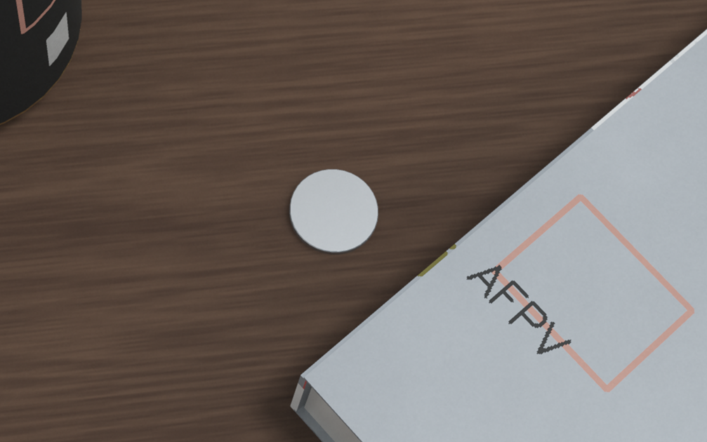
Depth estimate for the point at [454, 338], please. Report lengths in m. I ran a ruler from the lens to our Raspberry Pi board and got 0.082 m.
0.357 m

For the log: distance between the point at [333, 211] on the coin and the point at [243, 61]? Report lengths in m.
0.046 m

